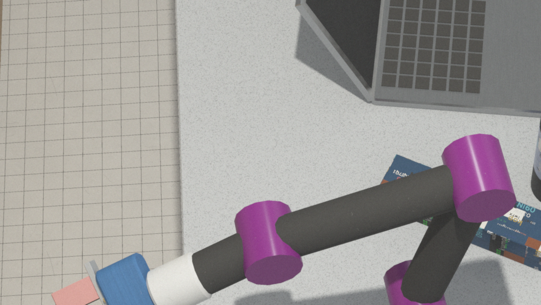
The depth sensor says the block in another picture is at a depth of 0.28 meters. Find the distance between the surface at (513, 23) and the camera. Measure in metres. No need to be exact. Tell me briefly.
Looks like 2.1 meters.
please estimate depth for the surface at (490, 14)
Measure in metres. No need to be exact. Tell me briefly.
2.1 meters.
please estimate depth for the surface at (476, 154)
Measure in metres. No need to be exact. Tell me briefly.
About 1.6 meters from the camera.
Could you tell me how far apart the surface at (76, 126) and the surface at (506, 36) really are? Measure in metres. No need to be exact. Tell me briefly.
The distance is about 1 meter.
